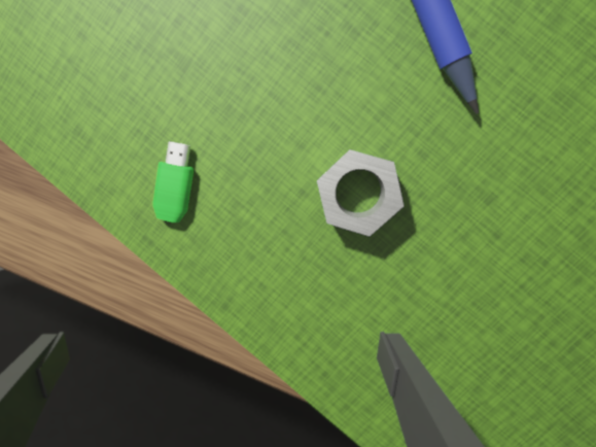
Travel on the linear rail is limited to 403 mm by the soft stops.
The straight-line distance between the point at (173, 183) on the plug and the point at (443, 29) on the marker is 131 mm.
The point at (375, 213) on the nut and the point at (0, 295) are 796 mm apart.
